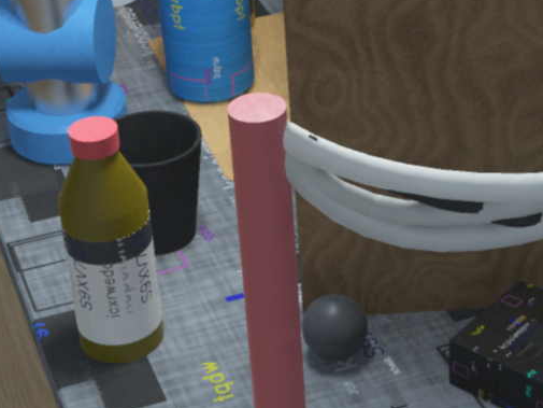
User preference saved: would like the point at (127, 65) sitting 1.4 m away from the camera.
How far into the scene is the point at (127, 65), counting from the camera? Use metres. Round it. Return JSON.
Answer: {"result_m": 1.39}
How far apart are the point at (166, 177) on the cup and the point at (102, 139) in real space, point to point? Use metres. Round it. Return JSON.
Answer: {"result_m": 0.14}
